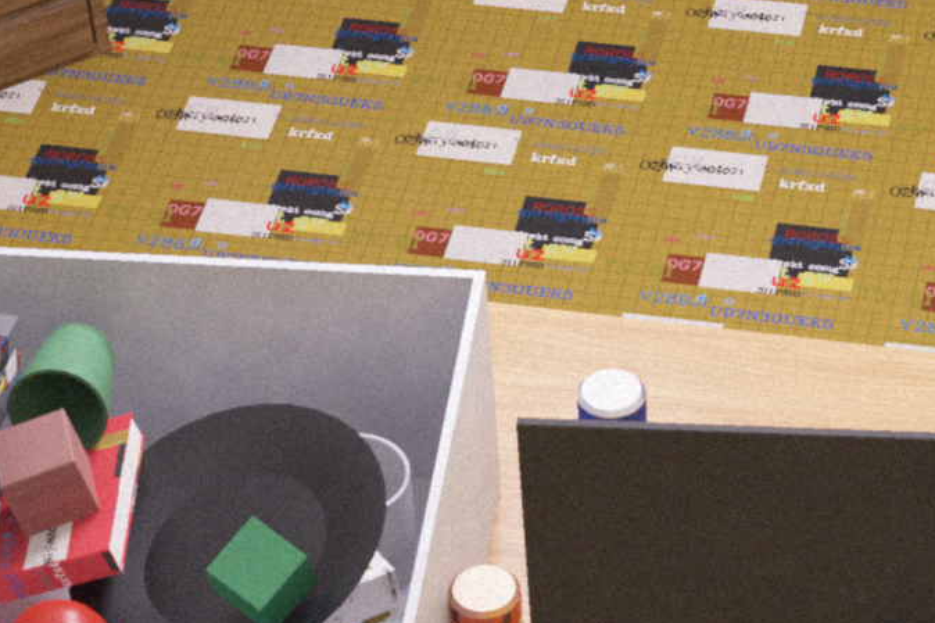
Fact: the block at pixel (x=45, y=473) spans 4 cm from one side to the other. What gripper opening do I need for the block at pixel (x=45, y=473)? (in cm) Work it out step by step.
Actual size = 4.0 cm, as given
No estimate is needed, so the answer is 4.0 cm.
